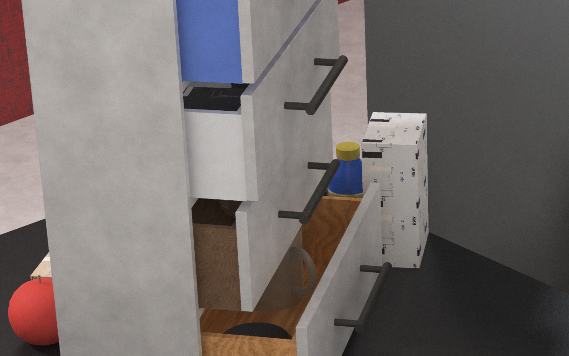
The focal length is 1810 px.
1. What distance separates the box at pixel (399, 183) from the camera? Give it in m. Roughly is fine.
approximately 2.2 metres
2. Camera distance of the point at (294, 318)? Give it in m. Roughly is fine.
approximately 2.1 metres
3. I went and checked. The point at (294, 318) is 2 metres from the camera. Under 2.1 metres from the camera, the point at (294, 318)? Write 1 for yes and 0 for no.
1
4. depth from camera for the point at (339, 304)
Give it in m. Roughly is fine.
approximately 1.9 metres
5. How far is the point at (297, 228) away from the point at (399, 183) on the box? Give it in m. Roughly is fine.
approximately 0.2 metres
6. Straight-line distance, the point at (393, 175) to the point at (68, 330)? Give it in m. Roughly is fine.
approximately 0.5 metres
